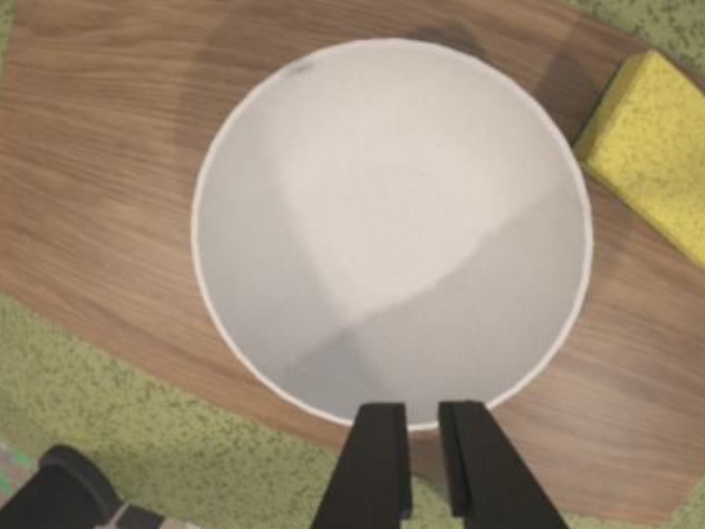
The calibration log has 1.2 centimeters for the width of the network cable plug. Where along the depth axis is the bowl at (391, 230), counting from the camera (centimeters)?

20.7

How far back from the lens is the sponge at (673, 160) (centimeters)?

14.5

